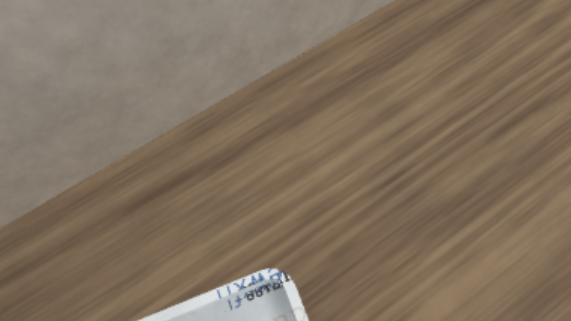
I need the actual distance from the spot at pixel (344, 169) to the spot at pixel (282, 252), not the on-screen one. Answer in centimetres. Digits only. 6.6
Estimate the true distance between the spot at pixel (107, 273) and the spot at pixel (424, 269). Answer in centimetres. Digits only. 18.9
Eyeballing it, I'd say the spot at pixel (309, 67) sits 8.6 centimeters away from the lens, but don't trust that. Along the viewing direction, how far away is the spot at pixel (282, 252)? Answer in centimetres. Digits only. 23.7
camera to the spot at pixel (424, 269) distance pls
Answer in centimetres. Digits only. 22.7
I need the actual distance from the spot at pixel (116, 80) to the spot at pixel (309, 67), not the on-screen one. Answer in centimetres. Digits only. 53.8
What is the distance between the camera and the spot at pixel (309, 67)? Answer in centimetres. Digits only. 28.4
